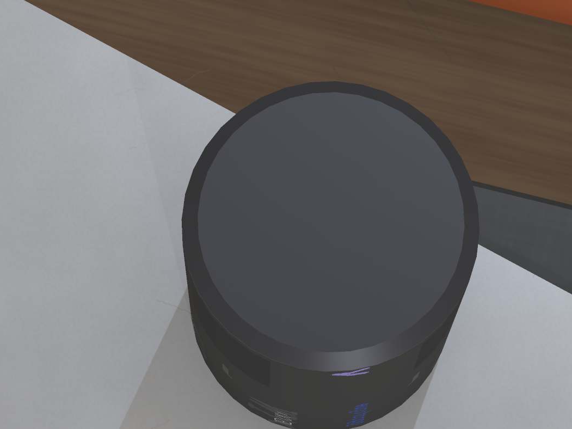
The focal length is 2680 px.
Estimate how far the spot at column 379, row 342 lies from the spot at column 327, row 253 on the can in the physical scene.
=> Just about 1 inch.
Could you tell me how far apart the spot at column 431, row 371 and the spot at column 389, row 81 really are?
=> ~34.8 inches
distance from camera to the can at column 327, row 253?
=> 26 inches, roughly.
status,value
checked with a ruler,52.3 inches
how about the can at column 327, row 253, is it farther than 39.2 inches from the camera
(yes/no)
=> Yes.
